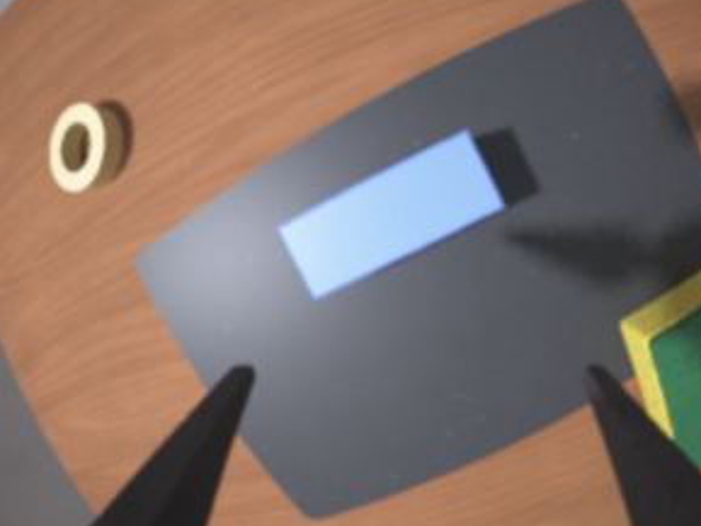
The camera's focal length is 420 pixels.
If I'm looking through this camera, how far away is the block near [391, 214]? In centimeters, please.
About 16.9 cm
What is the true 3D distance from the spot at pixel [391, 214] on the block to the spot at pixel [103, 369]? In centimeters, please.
About 24 cm
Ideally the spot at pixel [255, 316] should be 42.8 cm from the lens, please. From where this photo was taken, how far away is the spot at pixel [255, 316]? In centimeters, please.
About 23.1 cm
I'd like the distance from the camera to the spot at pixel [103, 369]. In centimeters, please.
About 26.5 cm
